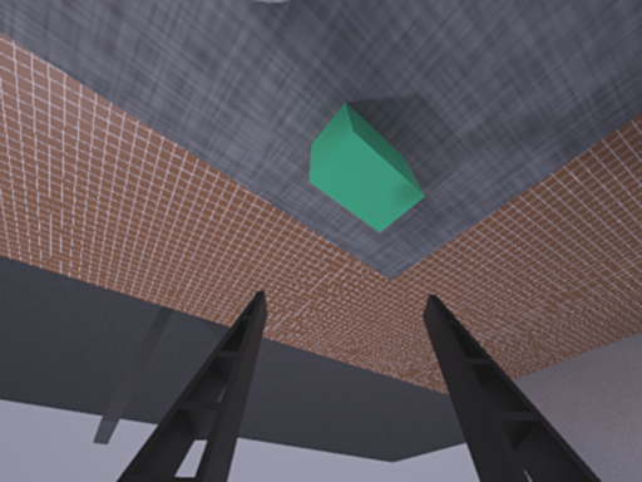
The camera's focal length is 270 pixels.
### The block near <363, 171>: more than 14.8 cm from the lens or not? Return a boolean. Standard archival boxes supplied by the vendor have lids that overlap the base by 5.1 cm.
true

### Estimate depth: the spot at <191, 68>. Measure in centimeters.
around 21.2 cm

